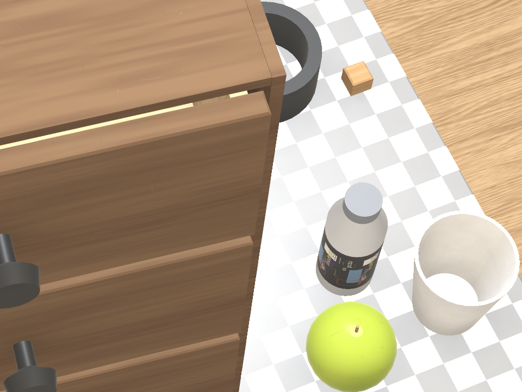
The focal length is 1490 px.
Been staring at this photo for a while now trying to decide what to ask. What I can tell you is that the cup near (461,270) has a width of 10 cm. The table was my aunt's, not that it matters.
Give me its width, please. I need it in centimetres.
10 cm.
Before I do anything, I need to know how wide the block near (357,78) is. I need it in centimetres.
Roughly 2.4 cm.
